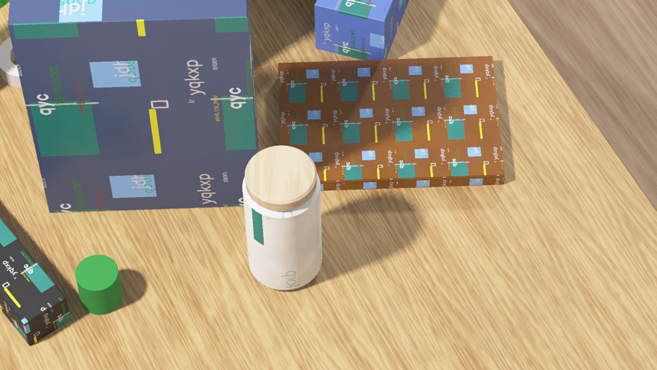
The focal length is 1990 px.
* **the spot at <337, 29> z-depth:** 6.7 ft
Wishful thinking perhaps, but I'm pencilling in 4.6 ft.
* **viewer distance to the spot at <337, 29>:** 6.7 ft
